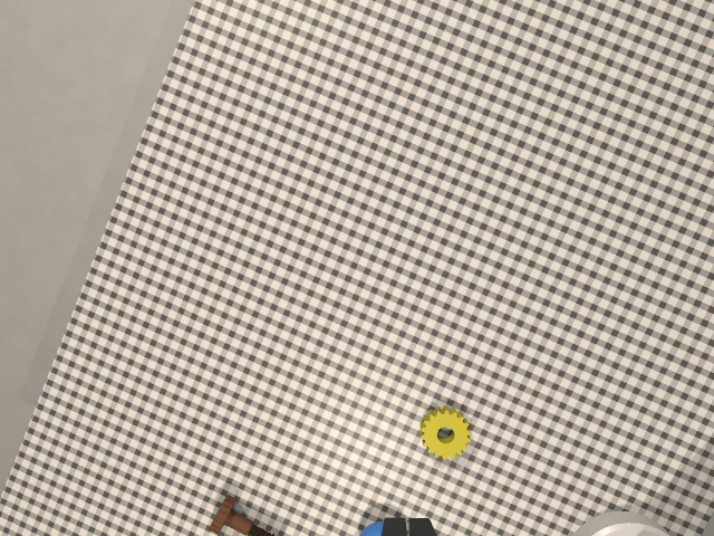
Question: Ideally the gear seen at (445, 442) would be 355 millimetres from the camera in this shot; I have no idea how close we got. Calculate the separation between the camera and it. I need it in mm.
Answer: 416 millimetres, roughly.

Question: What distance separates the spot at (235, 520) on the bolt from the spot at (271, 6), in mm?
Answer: Just about 404 millimetres.

